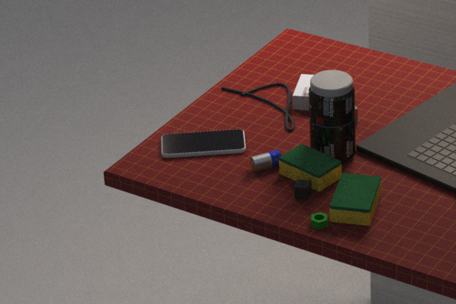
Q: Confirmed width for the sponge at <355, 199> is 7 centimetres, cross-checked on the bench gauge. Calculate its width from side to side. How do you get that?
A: Actual size ~ 7.0 cm (as stated)
There's nothing to calculate: the width is 7.0 cm.
